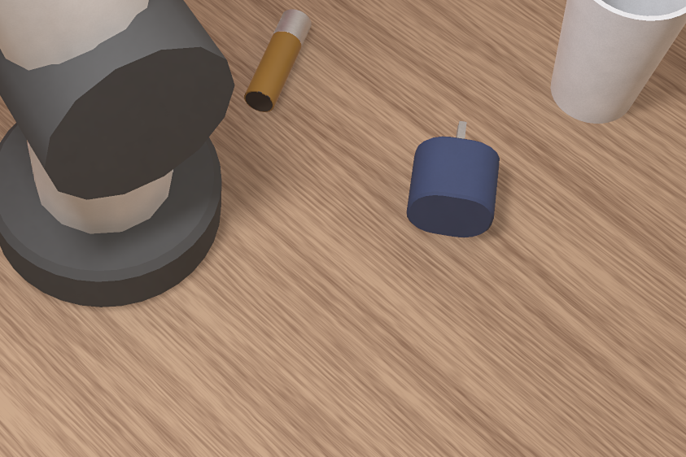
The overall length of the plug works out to 6 centimeters.
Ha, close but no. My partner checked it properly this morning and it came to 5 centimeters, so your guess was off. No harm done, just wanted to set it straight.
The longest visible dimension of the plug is 5 centimeters.
